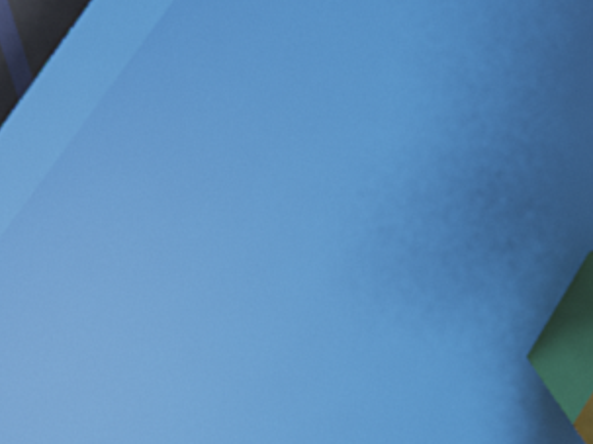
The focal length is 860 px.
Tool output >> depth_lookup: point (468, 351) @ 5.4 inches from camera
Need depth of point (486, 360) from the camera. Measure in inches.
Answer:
Approx. 5.4 inches.
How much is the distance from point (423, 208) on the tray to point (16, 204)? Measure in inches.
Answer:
Approx. 2.3 inches.
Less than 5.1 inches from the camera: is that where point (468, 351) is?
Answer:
No.
